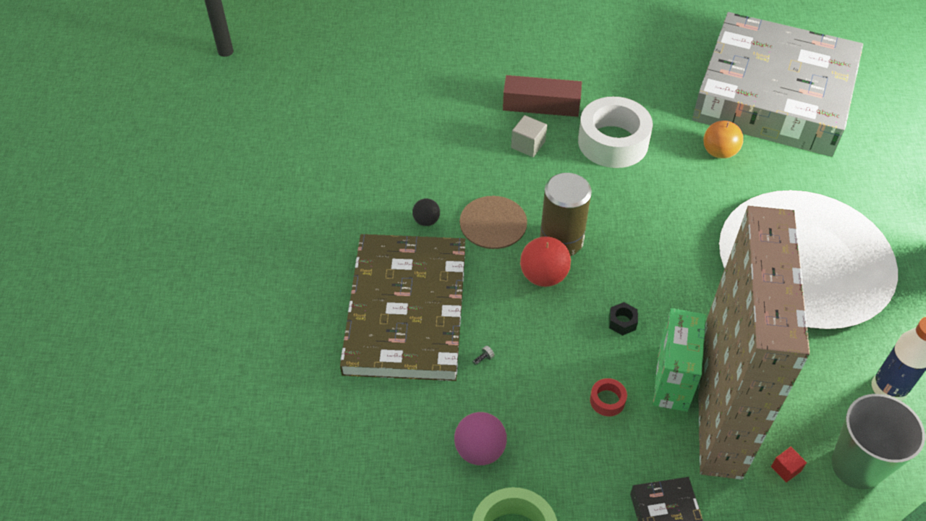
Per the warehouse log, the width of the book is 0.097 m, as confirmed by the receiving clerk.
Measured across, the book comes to 0.097 m.
